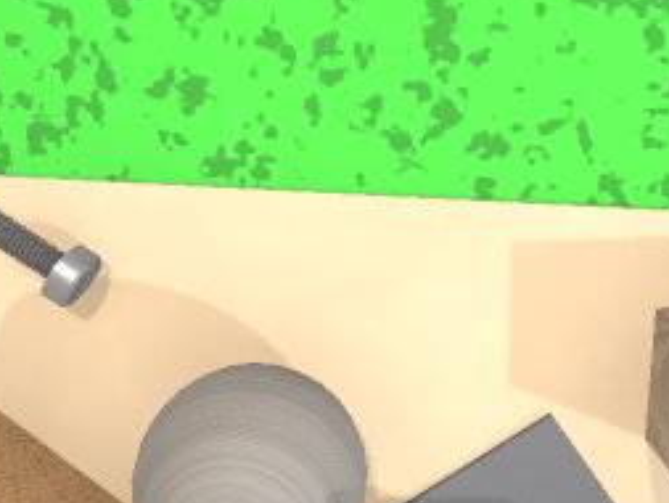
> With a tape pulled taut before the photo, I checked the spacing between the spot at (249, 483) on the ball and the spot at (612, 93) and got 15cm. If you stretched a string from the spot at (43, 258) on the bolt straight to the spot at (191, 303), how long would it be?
4.4cm.
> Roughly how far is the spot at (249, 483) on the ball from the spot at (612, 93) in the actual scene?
15cm.
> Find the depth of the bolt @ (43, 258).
20.2cm.
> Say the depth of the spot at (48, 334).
22.1cm.
